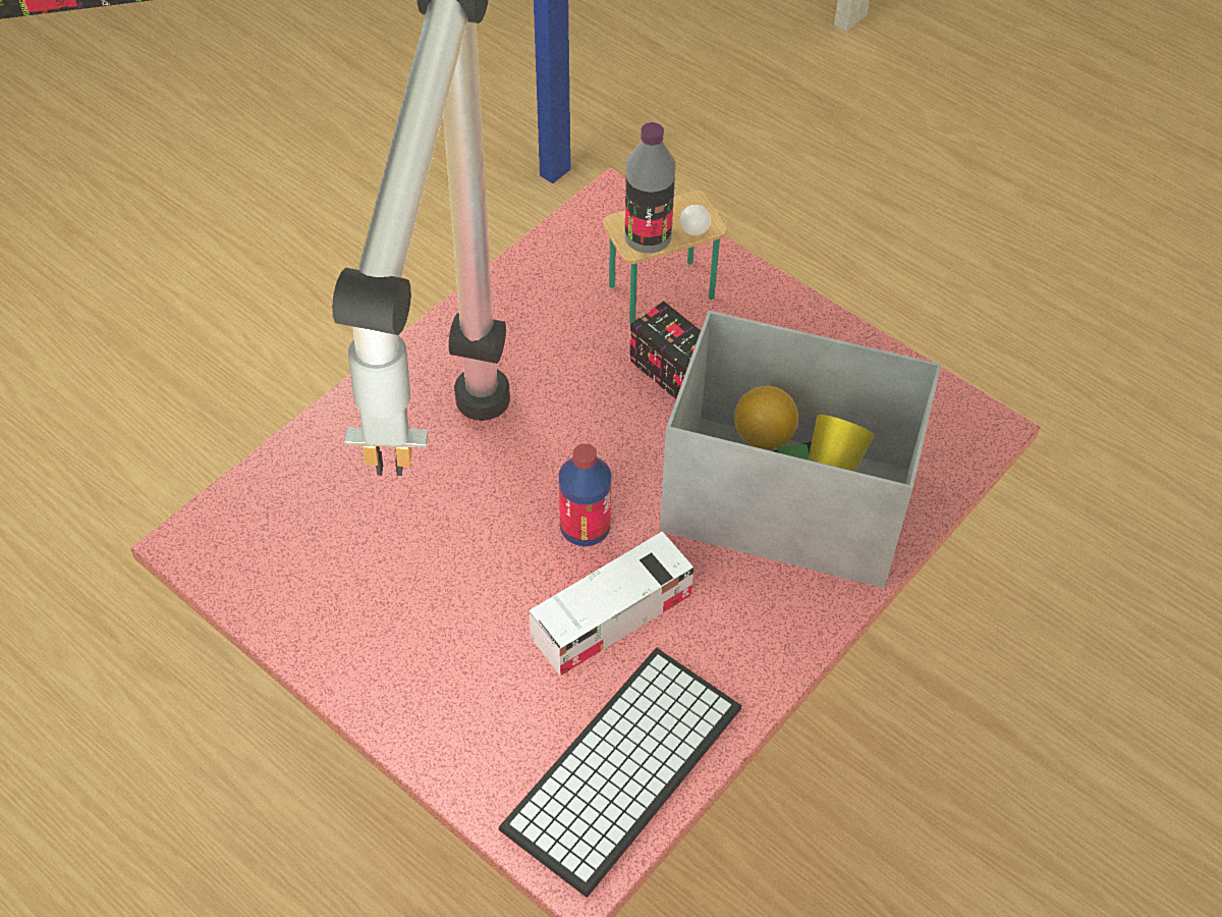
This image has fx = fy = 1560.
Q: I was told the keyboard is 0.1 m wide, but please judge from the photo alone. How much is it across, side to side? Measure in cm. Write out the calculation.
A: Distance ≈ 182.9 cm
Endpoints: (580, 735), (663, 803)
Apparent size = √((663 − 580)² + (803 − 735)²) = 107 px
True size = distance × apparent size ÷ focal length = 182.9 × 107 ÷ 1560 = 12.5 cm
